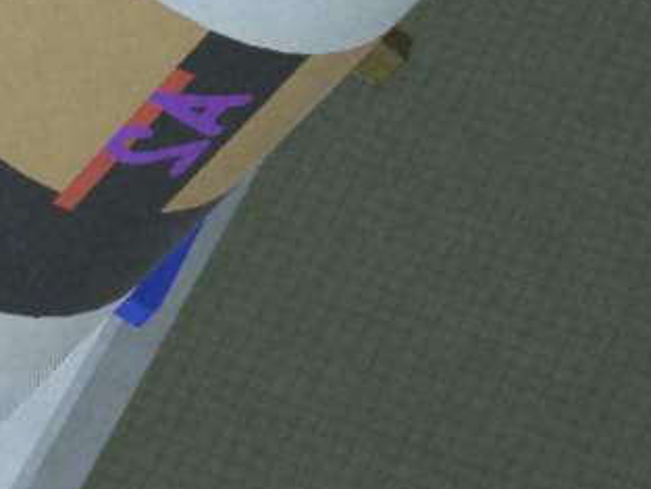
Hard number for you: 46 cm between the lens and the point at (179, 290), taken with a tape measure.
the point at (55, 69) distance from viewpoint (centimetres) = 27
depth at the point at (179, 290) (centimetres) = 46
